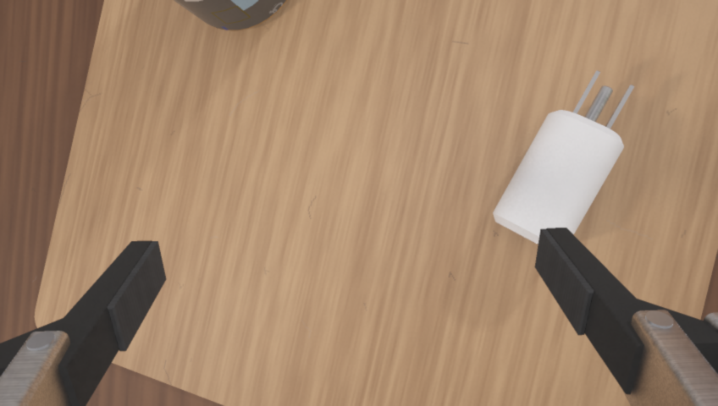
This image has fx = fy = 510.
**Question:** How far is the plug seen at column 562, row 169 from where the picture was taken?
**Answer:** Estimated at 7.1 inches.

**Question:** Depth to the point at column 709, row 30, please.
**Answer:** Its depth is about 7.8 inches.

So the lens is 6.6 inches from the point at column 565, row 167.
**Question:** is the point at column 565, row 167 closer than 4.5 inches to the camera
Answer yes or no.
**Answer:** no

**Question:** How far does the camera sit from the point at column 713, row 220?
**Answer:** The depth is 7.1 inches.

